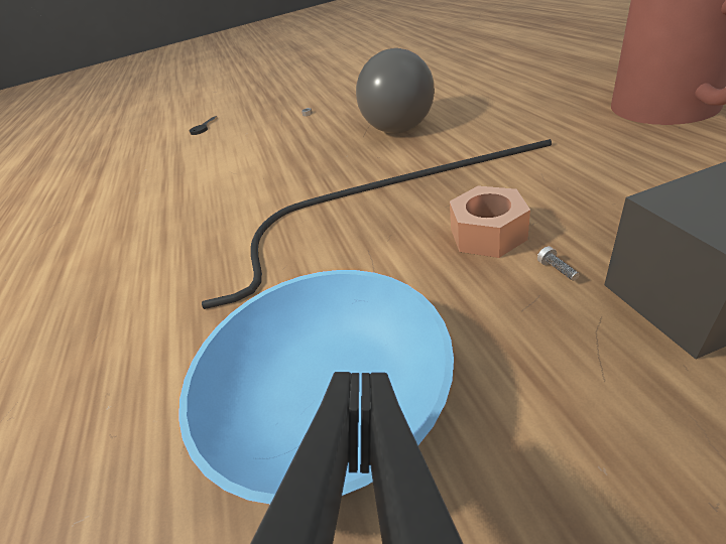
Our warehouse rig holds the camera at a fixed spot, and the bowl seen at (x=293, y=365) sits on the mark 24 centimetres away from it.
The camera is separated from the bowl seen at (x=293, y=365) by 24 centimetres.
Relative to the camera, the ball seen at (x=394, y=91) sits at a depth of 41 centimetres.
